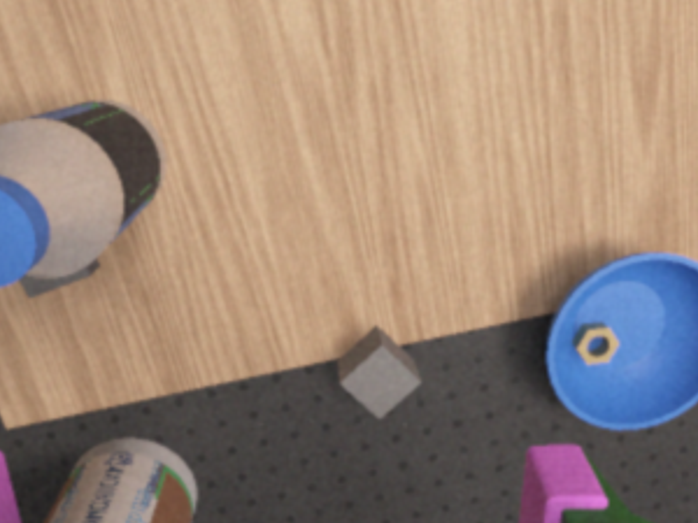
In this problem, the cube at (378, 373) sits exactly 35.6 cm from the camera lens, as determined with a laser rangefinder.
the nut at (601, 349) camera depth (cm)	37.9
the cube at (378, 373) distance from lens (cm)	35.6
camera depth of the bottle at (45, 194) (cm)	22.7
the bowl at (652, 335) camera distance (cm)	38.5
